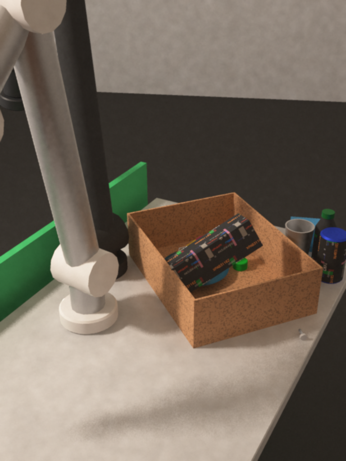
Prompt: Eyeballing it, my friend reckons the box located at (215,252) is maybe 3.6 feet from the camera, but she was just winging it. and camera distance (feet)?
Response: Approximately 4.3 feet.

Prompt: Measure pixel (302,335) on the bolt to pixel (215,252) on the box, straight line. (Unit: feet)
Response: Approximately 0.8 feet.

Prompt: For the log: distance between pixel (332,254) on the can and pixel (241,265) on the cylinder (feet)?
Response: Approximately 0.7 feet.

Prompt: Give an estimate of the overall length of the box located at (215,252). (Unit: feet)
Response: Approximately 0.6 feet.

